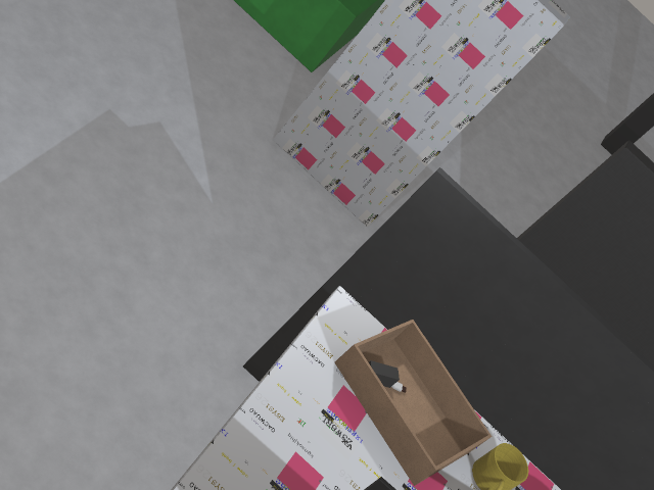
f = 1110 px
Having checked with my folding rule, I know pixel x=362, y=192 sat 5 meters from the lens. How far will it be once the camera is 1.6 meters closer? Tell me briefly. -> Going by the figure you gave, it's 3.4 meters.
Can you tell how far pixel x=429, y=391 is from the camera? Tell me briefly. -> The depth is 3.22 meters.
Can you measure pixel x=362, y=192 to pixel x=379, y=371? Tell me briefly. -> 2 meters
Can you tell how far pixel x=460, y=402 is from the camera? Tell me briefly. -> Depth: 3.15 meters.
